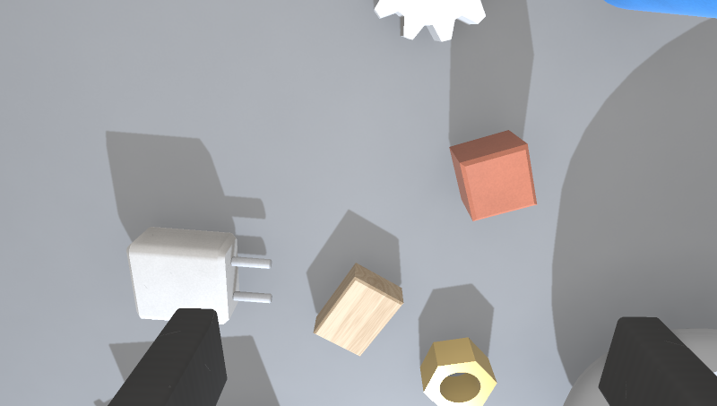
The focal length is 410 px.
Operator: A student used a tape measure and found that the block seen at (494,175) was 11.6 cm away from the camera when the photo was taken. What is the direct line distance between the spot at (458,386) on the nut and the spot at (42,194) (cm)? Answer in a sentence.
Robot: A straight line from the spot at (458,386) on the nut to the spot at (42,194) would be 17.2 cm long.
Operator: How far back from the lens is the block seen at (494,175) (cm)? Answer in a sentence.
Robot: The camera depth at the block seen at (494,175) is 11.6 cm.
